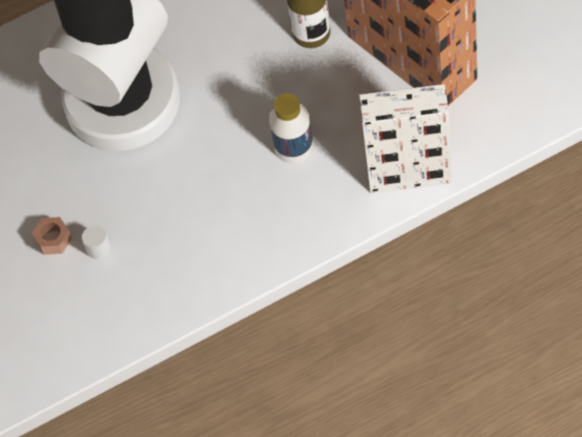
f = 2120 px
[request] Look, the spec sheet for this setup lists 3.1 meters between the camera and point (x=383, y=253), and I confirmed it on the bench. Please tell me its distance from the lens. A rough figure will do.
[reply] 3.1 meters
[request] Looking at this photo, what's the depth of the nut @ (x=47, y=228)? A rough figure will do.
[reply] 2.4 meters
